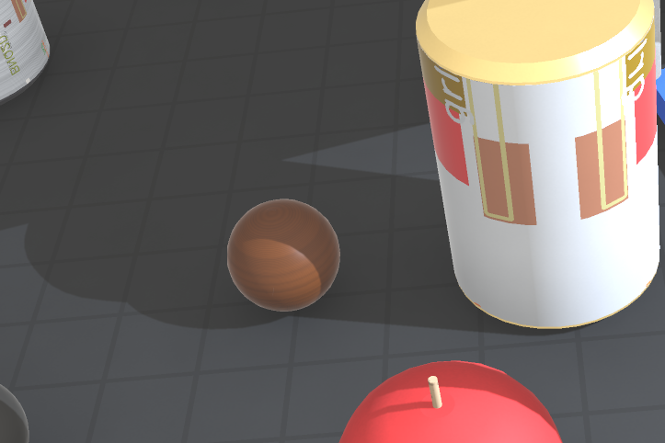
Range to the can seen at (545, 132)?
Approximately 40.4 cm.
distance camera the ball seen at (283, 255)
Roughly 46 cm from the viewpoint.
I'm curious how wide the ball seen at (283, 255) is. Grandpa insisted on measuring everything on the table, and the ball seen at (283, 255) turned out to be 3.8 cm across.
3.8 cm
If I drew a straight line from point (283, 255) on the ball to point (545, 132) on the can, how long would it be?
It comes to 10.8 cm.
